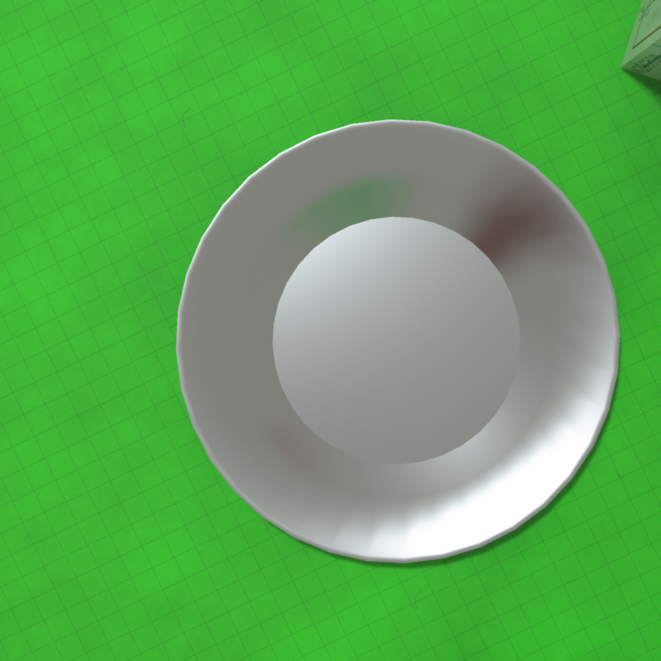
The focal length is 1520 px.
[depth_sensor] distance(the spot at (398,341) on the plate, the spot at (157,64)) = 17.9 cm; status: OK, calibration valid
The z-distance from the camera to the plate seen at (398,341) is 74.3 cm.
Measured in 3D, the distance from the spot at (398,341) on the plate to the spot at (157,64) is 17.9 cm.
